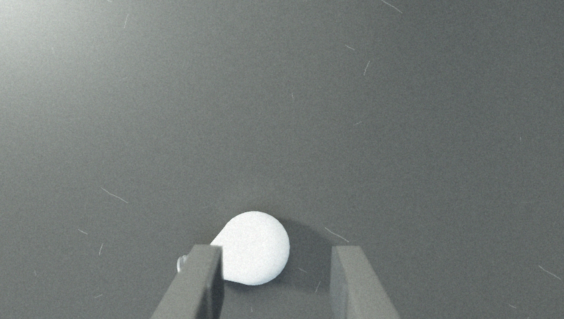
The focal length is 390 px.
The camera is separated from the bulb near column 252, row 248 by 27.6 cm.
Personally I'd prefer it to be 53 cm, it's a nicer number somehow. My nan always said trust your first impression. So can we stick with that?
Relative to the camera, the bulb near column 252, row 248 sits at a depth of 27.6 cm.
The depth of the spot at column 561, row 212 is 32.8 cm.
